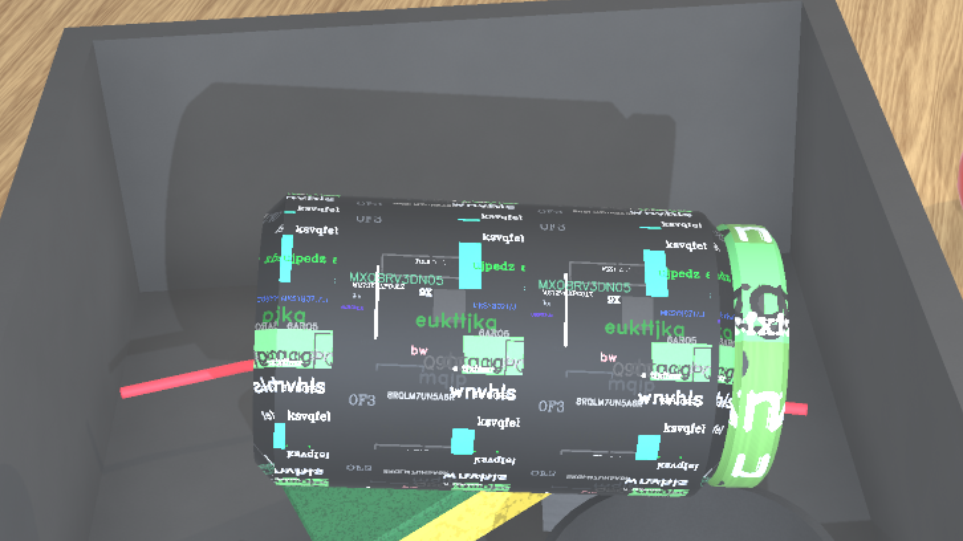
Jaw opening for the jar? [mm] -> 80 mm.
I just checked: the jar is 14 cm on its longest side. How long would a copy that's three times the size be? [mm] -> 420 mm.
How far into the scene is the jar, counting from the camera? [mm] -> 494 mm.
